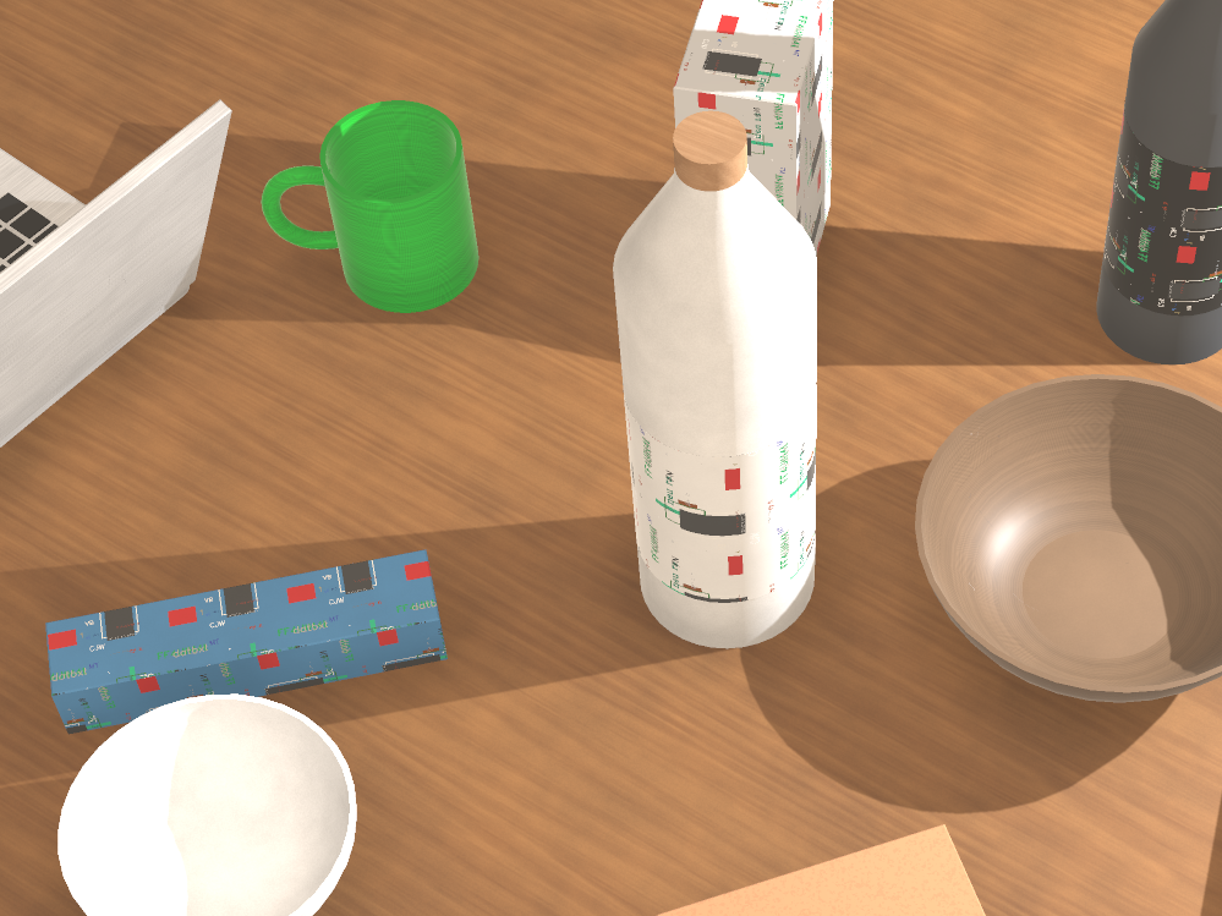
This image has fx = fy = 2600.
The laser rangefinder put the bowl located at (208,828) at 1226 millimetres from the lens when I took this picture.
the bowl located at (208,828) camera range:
1226 millimetres
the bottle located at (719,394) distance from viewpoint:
1122 millimetres
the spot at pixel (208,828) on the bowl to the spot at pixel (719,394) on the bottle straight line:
330 millimetres
